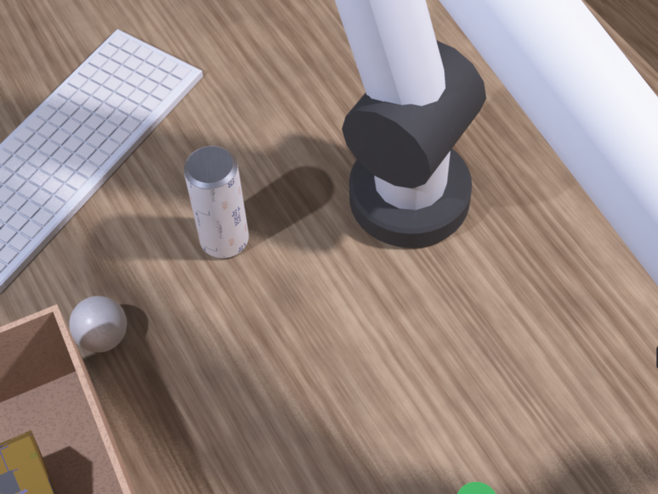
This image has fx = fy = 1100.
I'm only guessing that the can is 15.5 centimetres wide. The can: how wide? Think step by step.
Distance from the camera ≈ 110.2 cm
Endpoints: (191, 206), (242, 197)
Span in pixels = √((242 - 191)² + (206 - 197)²) = 52 px
Physical span = distance from the camera × span in pixels / focal length = 110.2 × 52 / 1100 = 5.2 cm
